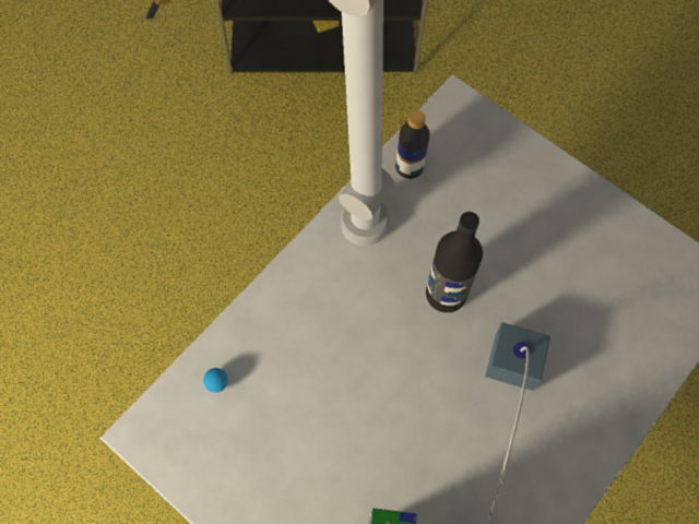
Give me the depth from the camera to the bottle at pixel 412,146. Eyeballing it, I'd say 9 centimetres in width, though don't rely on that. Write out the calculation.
Actual span ≈ 5.2 cm
Edge pixels: (399, 142), (427, 147)
Span in pixels = √((427 - 399)² + (147 - 142)²) = 28 px
Focal length ≈ 870 px
Depth = focal length × actual span / span in pixels = 870 × 5.2 / 28 = 161.6 cm
